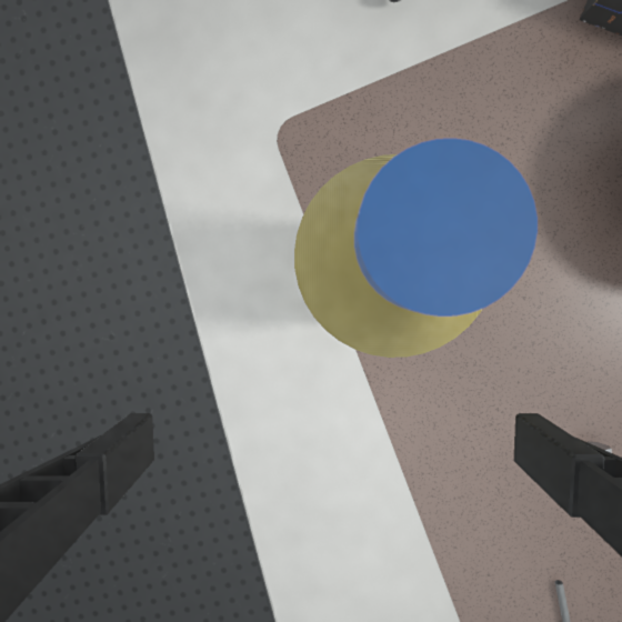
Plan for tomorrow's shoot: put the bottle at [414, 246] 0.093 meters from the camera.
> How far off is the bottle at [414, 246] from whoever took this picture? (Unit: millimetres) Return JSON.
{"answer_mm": 71}
